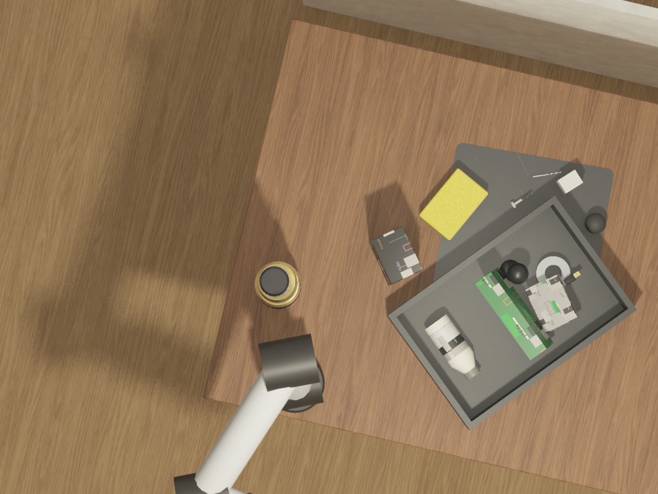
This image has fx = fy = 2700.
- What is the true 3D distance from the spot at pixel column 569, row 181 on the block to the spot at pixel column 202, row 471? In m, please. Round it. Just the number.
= 0.9
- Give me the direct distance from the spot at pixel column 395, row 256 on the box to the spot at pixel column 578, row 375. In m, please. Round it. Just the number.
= 0.4
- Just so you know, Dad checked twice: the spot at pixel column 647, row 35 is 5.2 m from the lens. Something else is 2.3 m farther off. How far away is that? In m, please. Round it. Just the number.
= 7.5
